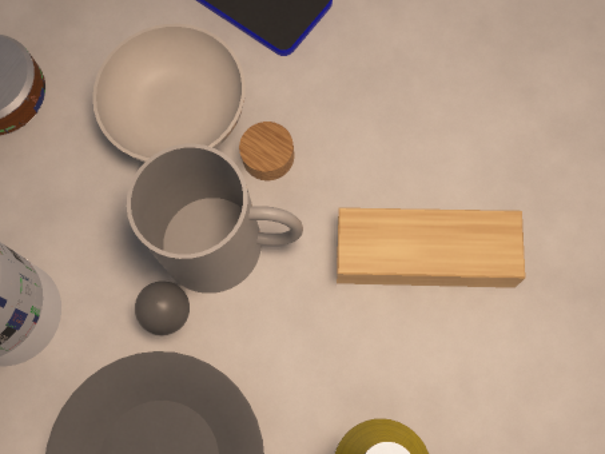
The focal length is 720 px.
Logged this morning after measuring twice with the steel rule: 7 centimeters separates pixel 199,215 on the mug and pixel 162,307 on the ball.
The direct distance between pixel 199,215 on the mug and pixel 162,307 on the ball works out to 7 centimeters.
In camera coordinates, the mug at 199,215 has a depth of 44 centimeters.
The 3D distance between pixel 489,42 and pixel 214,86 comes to 18 centimeters.
